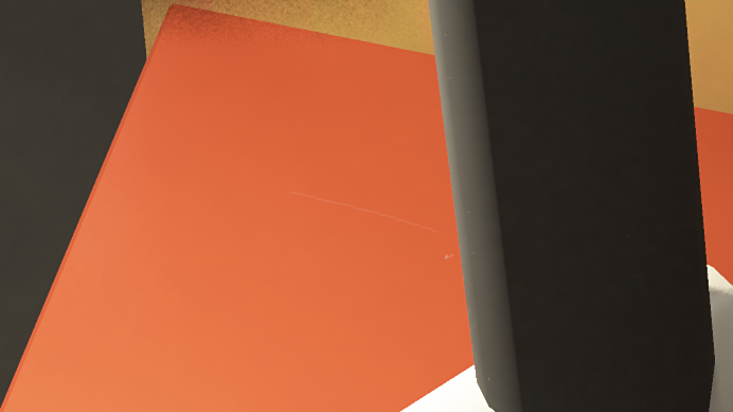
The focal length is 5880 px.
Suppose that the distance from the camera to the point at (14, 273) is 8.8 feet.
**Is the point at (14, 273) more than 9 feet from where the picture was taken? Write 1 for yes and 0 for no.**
0

